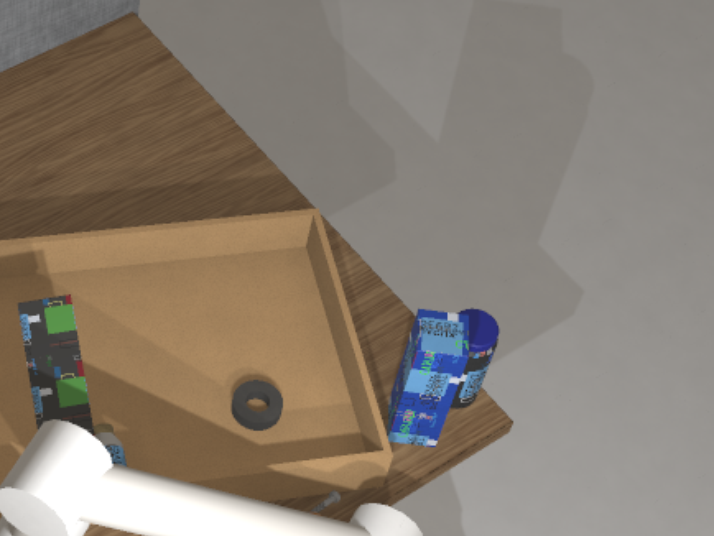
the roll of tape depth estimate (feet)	8.2
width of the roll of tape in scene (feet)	0.2
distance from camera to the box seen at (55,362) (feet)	7.9
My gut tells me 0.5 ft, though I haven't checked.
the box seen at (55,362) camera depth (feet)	7.9
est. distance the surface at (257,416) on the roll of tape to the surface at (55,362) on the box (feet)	0.9
